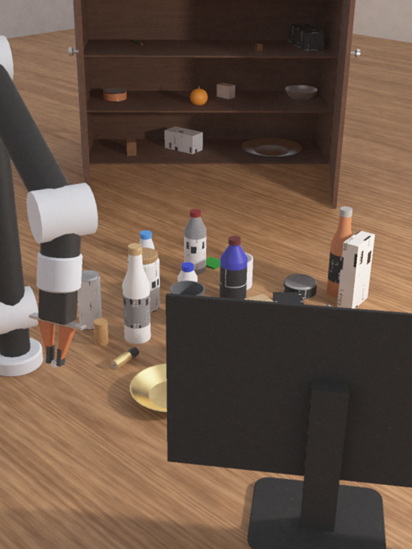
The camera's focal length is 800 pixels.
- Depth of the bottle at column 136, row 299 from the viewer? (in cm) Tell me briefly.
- The depth of the bottle at column 136, row 299 is 176.4cm.
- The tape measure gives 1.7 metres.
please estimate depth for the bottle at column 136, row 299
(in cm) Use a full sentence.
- The distance from the camera to the bottle at column 136, row 299 is 170cm.
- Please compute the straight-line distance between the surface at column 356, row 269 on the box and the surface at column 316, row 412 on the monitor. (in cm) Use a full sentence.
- Taking depth into account, the surface at column 356, row 269 on the box and the surface at column 316, row 412 on the monitor are 74.3cm apart.
